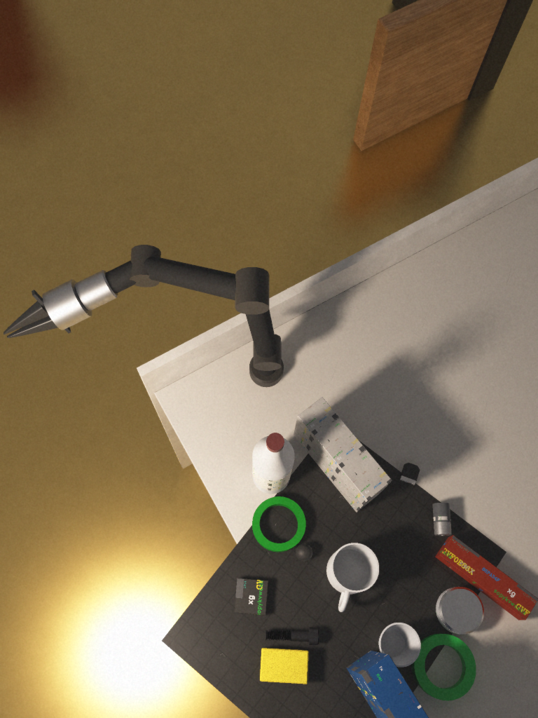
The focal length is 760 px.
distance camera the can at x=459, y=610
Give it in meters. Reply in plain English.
Approximately 1.43 m.
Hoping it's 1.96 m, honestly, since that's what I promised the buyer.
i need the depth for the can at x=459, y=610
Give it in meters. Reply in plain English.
Approximately 1.43 m.
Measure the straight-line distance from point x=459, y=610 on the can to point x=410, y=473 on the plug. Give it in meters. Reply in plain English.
0.27 m or so.
